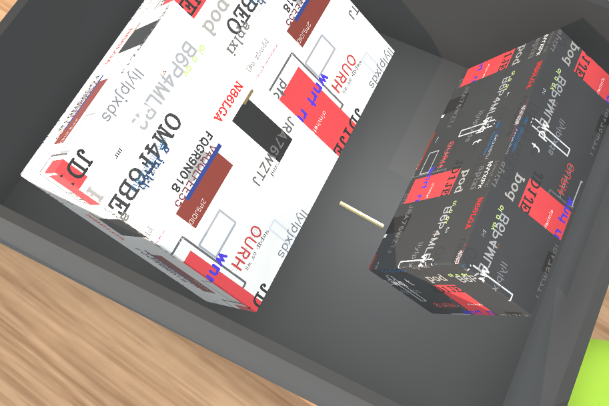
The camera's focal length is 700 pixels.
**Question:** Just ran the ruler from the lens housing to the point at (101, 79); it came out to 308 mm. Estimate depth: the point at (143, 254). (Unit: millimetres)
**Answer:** 333

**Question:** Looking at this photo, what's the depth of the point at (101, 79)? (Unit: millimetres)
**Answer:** 308

